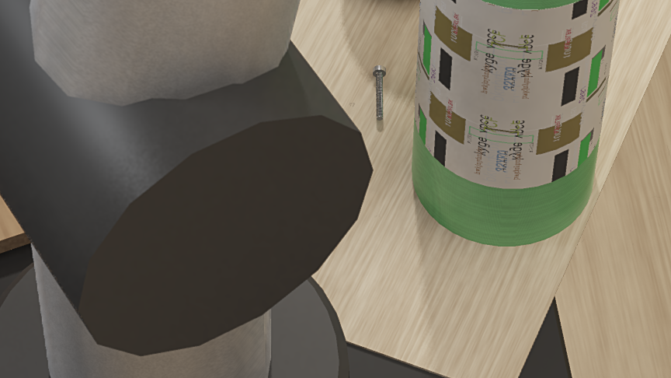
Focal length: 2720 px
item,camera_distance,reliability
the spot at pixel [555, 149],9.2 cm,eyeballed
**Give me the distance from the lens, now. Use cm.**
Seen from the camera, the spot at pixel [555, 149] lies at a depth of 106.2 cm.

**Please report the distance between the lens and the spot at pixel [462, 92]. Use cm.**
The spot at pixel [462, 92] has a depth from the camera of 103.8 cm.

